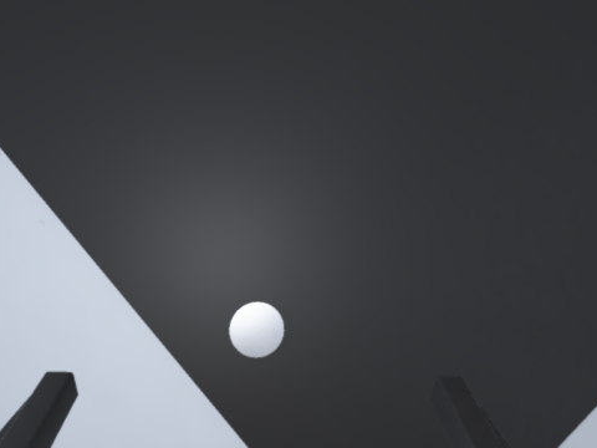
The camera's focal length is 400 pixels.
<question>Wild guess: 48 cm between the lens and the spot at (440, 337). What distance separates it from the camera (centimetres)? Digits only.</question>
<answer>18.2</answer>
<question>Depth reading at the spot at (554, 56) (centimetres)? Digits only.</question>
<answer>20.2</answer>
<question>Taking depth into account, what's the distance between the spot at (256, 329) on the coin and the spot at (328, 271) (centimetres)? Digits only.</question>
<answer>3.9</answer>
